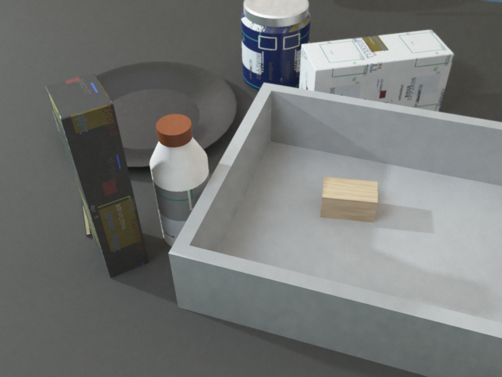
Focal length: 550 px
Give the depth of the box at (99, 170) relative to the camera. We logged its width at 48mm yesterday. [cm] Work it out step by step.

Actual span ≈ 4.8 cm (given)
Edge pixels: (76, 182), (127, 166)
Apparent span = sqrt((127 - 76)^2 + (182 - 166)^2) = 53 px
Distance = focal length * actual span / apparent span = 550 * 4.8 / 53 = 49.8 cm
